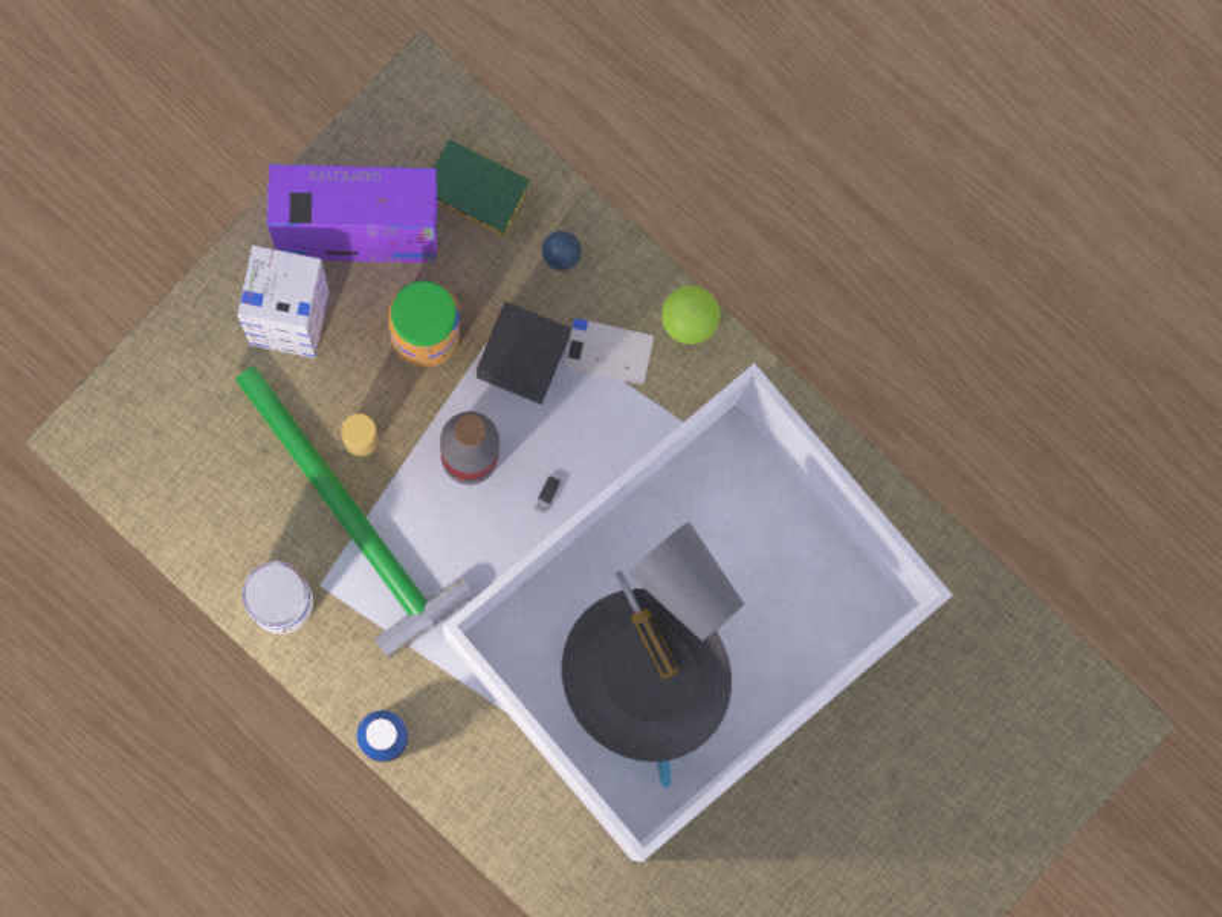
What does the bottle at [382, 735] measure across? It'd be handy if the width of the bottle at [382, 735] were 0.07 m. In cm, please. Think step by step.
Depth ≈ 343.1 cm
Edges: (358, 736), (407, 736)
Apparent span = 407 - 358 = 49 px
Focal length ≈ 3400 px
True span = depth × apparent span / focal length = 343.1 × 49 / 3400 = 4.9 cm
